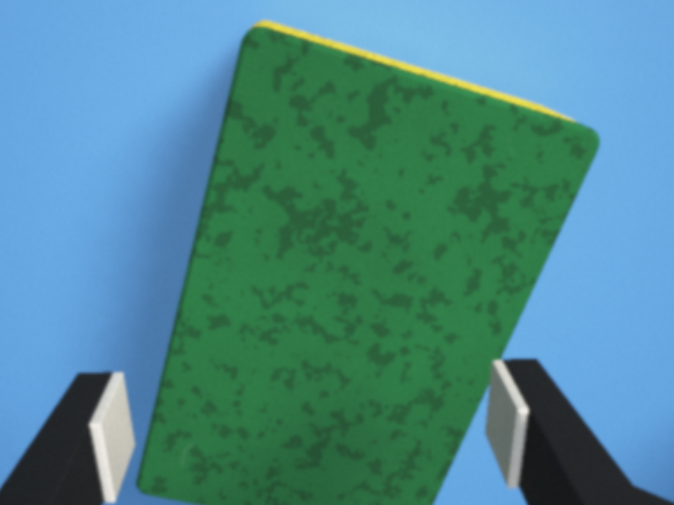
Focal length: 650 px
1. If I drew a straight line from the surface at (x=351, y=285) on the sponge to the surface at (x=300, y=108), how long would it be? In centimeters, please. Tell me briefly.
Roughly 3.8 centimetres.
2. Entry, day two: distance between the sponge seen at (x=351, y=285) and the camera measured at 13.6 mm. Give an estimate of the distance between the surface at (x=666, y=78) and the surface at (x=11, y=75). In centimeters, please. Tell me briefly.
Looks like 15.1 centimetres.
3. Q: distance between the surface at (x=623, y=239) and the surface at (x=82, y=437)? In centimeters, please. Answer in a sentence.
I get 13.9 centimetres.
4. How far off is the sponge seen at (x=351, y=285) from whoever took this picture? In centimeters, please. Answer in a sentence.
Roughly 13.6 centimetres. The 13.6 mm figure must have the wrong number or unit.
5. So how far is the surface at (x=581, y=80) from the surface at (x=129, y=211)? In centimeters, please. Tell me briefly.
roughly 11.2 centimetres
